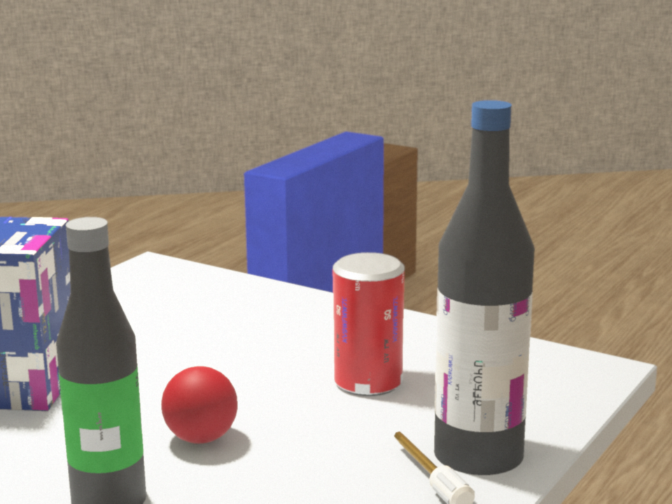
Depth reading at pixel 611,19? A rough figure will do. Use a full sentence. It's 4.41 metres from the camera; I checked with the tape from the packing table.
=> Pixel 611,19 is at a depth of 4.41 metres.
